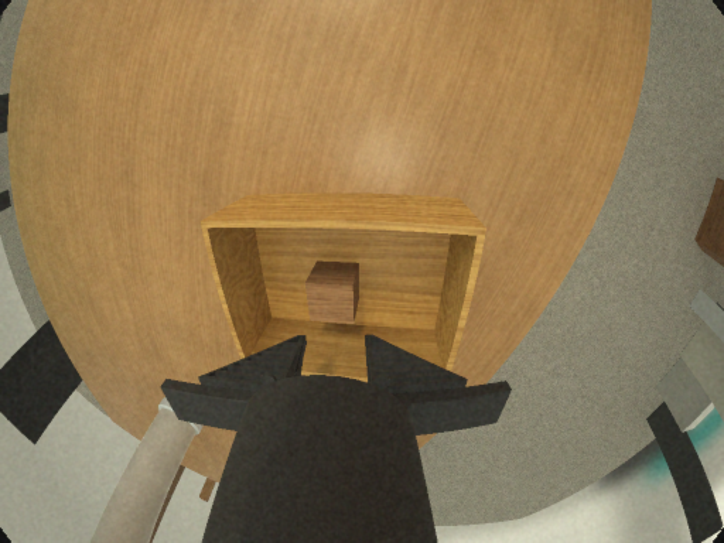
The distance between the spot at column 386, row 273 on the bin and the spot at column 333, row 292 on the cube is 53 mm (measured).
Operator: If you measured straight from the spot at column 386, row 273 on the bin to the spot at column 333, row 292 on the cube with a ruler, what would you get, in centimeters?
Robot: 5.3
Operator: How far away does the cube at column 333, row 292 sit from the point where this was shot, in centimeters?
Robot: 20.3
